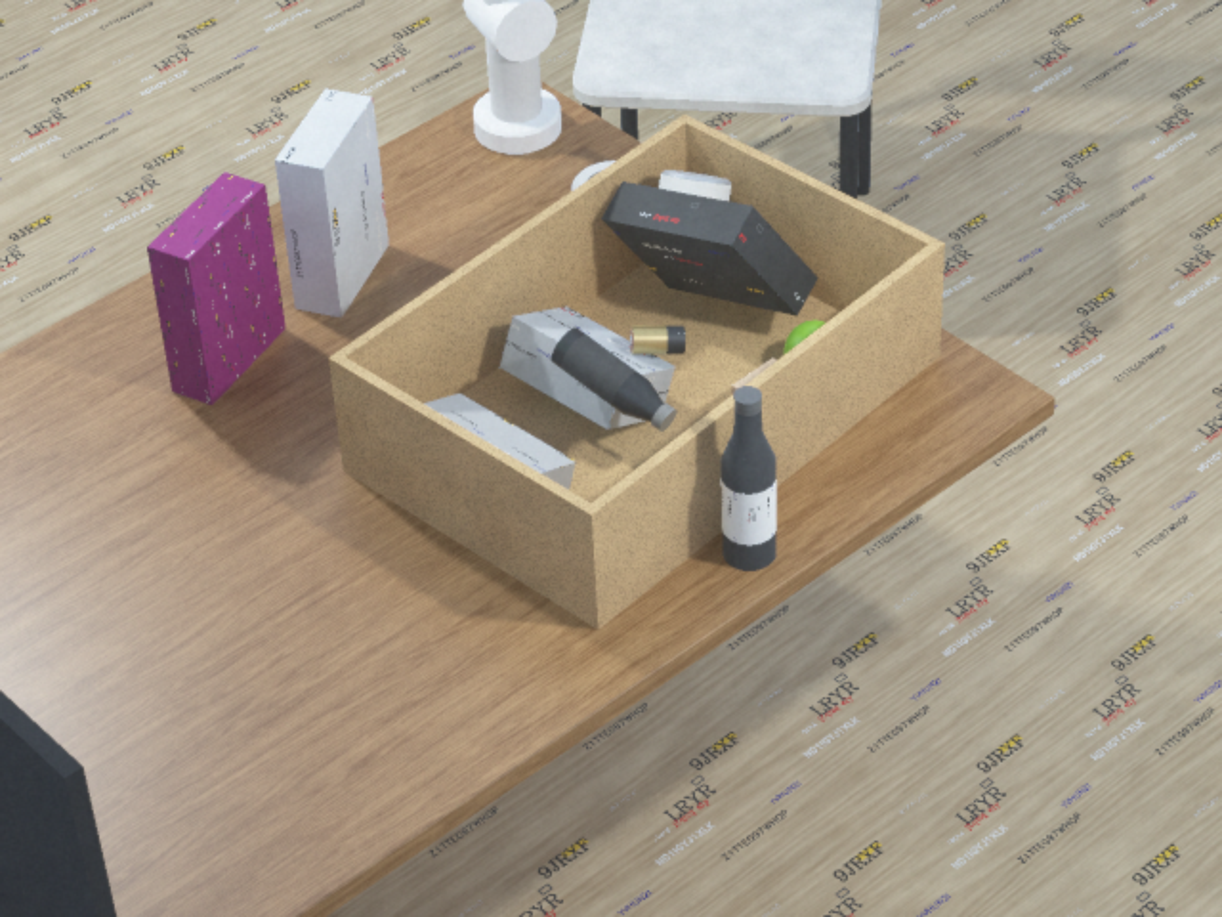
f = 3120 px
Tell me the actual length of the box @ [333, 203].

0.26m

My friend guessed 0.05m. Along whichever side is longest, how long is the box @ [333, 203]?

0.26m

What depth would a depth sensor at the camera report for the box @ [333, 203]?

3.7m

